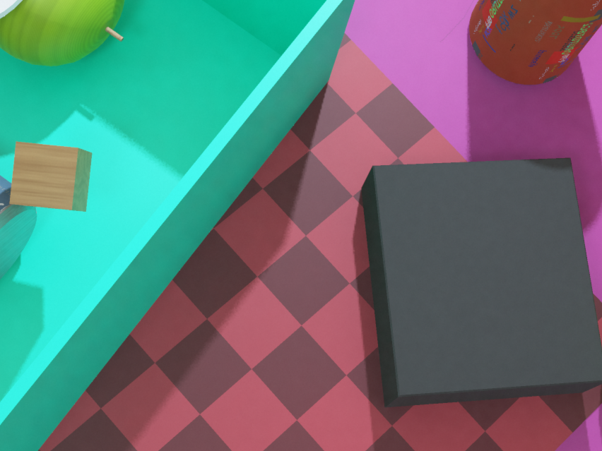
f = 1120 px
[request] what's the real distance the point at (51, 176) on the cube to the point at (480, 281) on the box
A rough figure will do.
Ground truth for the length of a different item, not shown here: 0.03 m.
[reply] 0.22 m
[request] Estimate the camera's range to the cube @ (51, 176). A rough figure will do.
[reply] 0.52 m
